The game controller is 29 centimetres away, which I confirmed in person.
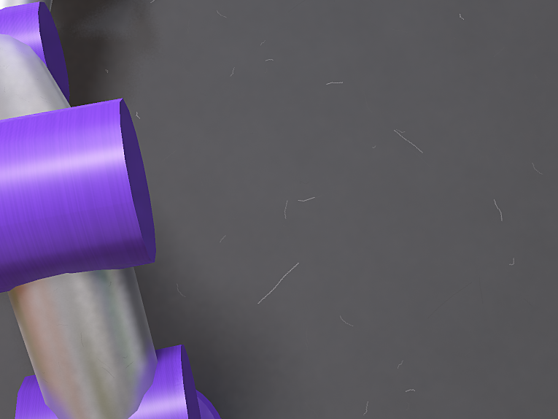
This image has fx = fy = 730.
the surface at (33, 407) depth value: 37.9 centimetres.
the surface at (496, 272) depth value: 60.7 centimetres.
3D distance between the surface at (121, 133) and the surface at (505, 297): 39.2 centimetres.
